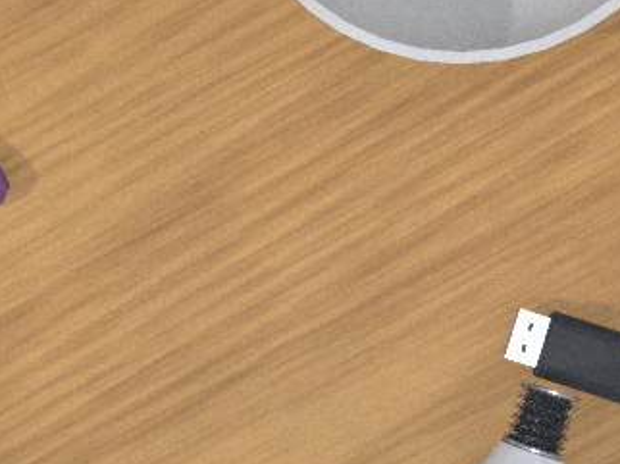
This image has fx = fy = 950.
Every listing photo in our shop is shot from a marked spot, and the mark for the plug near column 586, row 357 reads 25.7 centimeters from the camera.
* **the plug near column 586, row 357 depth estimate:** 25.7 centimeters
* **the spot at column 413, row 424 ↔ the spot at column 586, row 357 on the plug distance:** 5.1 centimeters
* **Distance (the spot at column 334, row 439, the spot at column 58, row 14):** 15 centimeters
